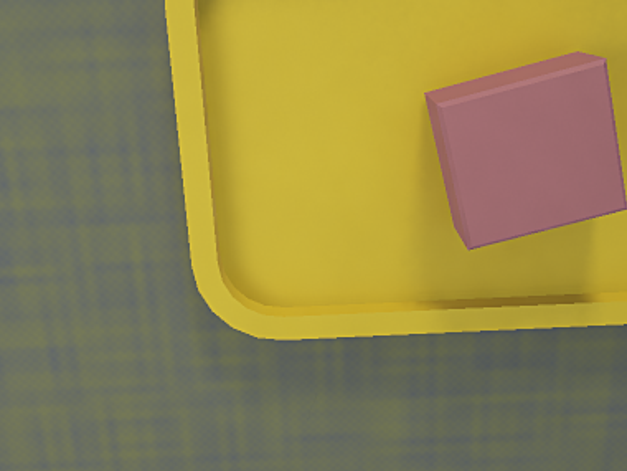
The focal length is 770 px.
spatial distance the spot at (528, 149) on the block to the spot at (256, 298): 9.1 centimetres.
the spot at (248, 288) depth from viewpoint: 23.3 centimetres.
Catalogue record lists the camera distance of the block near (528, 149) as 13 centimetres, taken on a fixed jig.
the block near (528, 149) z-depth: 13 centimetres.
